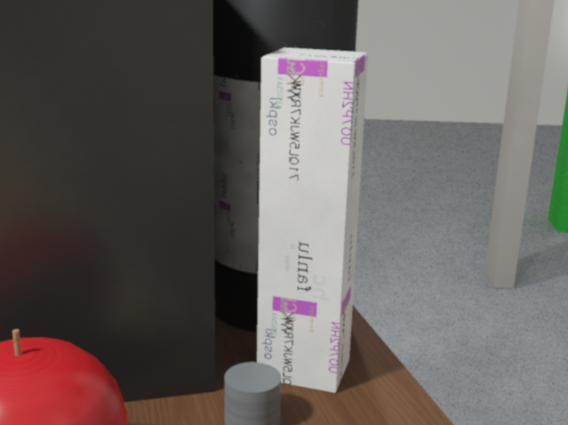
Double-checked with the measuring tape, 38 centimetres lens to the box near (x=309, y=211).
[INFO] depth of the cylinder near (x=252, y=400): 36 centimetres
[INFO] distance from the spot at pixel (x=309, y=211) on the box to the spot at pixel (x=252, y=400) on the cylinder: 10 centimetres
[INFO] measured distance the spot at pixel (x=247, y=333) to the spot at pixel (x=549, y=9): 208 centimetres
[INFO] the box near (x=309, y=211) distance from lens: 38 centimetres
